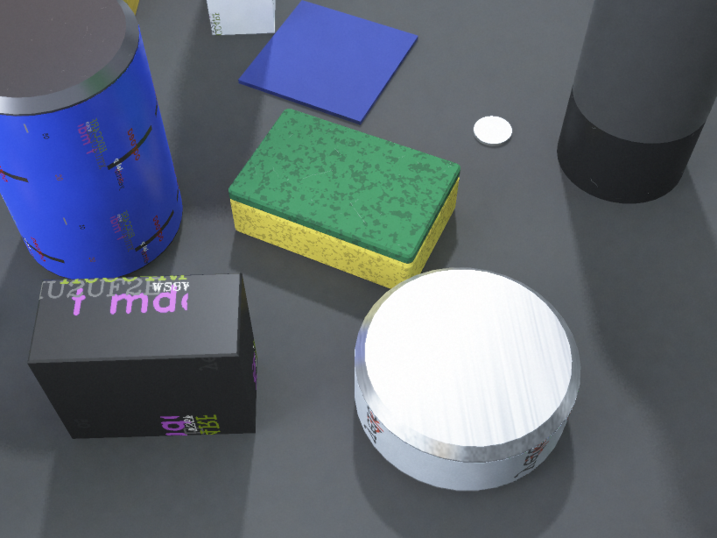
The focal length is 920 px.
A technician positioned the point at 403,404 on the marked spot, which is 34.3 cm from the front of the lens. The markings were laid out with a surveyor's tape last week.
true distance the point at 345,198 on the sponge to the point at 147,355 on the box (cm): 12.8
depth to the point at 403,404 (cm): 34.3
